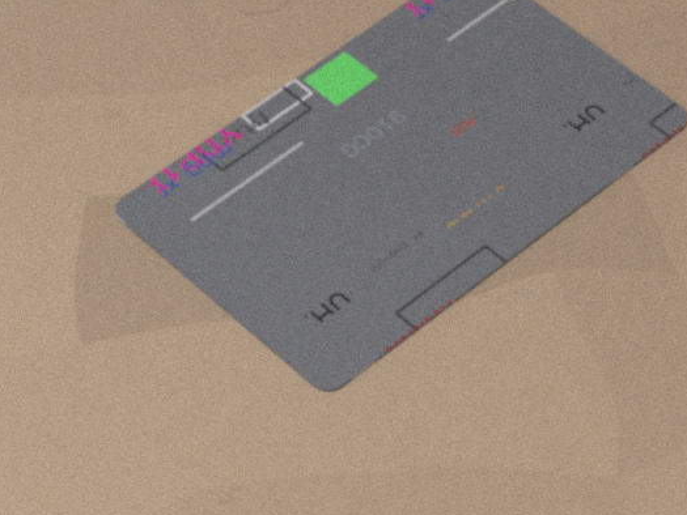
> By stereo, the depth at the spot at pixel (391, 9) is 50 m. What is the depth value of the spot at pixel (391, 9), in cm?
It looks closer to 50.1 cm, so I'd double-check that 50 m.
